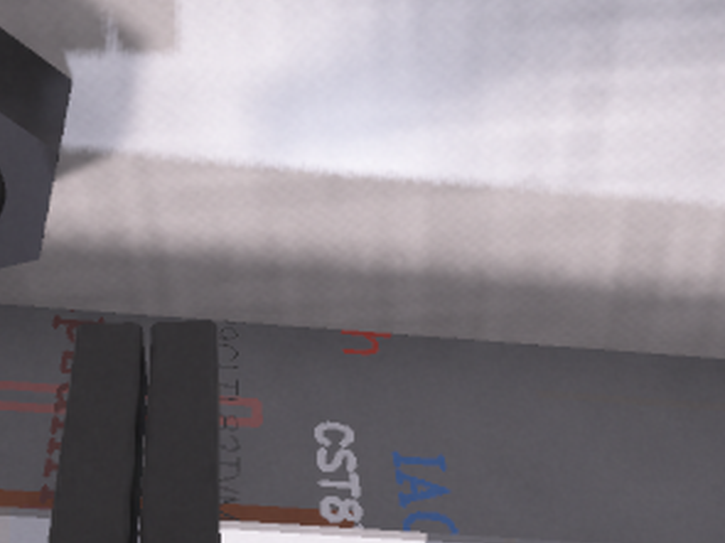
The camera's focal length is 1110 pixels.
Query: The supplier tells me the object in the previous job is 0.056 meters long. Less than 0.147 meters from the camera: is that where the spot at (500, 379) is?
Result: No.
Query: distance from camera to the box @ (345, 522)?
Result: 0.157 meters.
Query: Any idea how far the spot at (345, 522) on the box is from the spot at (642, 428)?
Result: 0.053 meters.
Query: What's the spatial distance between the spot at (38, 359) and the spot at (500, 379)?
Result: 0.073 meters.
